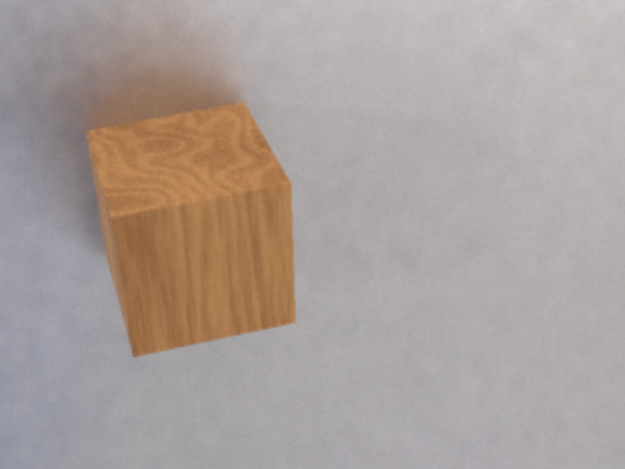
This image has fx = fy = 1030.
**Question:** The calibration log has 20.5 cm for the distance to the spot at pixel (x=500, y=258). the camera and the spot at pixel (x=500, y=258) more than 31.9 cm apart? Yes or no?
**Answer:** no

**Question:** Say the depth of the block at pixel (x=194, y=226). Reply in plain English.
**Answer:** The range from the camera to the block at pixel (x=194, y=226) is 14.6 cm.

